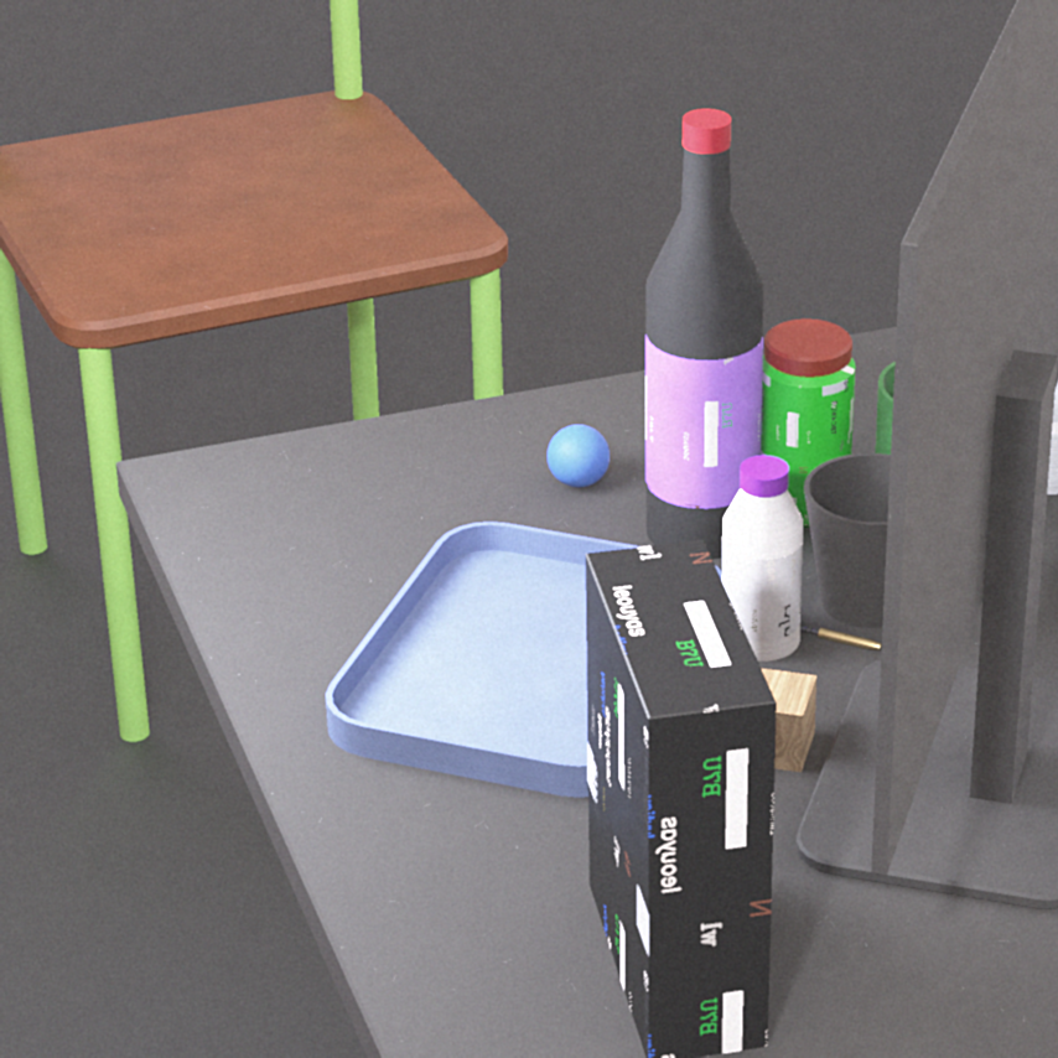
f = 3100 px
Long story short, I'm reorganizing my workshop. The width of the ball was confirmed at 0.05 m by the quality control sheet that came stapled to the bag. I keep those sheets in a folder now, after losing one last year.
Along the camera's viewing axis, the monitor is 2.06 m out.
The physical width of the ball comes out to 0.05 m.
